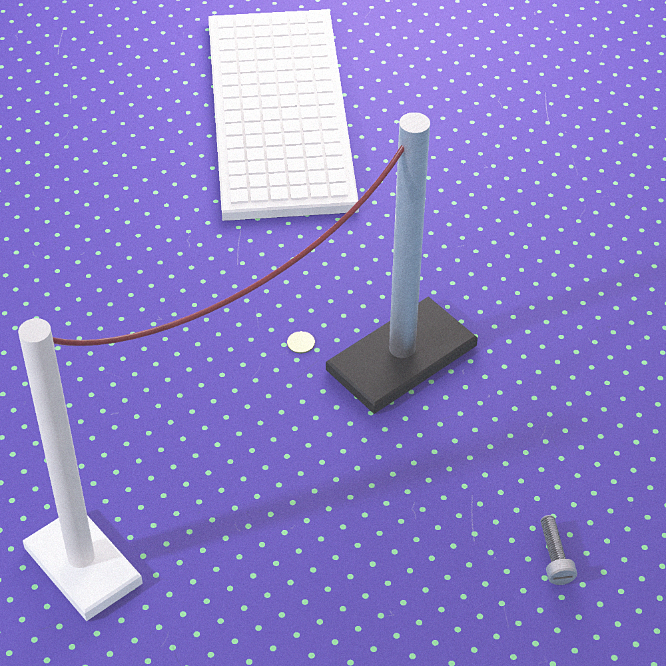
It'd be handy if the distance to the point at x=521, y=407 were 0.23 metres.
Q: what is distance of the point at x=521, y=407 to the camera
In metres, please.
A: I'd say 1.37 meters.
